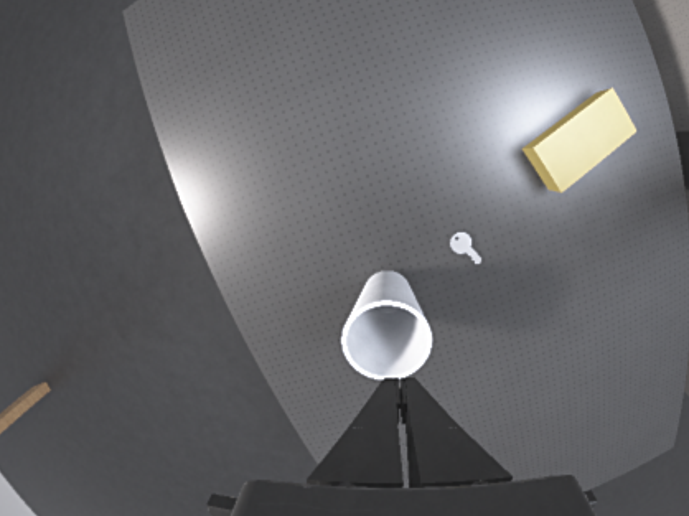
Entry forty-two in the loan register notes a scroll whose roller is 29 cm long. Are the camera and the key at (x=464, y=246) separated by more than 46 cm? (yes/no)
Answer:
No
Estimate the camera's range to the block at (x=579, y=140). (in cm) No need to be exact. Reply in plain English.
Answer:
I'd say 28 cm.
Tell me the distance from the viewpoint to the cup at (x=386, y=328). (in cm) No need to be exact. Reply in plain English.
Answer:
Close to 35 cm.
